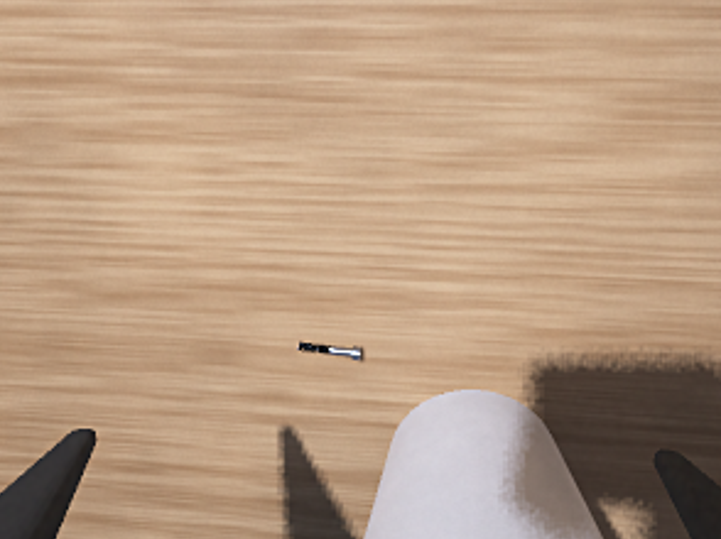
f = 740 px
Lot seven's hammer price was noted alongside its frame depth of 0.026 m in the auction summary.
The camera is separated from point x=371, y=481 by 0.26 m.
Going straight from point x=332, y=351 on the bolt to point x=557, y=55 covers 0.111 m.
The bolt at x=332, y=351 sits 0.238 m from the camera.
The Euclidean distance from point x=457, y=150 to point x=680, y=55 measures 0.064 m.
